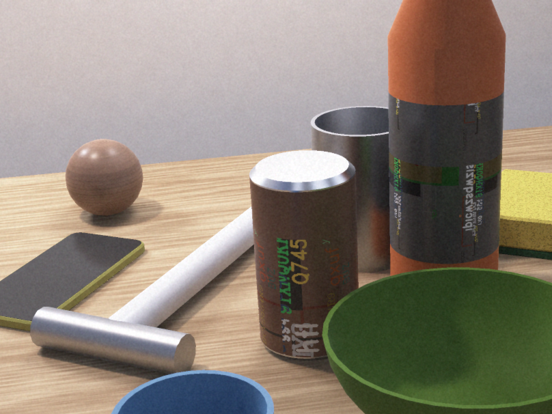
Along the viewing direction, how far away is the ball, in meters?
0.854 metres
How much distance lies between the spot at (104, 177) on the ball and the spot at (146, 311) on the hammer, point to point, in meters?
0.214 metres
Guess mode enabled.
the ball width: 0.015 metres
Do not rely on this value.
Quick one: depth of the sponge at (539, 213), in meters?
0.774 metres
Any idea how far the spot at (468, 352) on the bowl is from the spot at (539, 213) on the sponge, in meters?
0.189 metres
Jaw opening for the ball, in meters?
0.065 metres
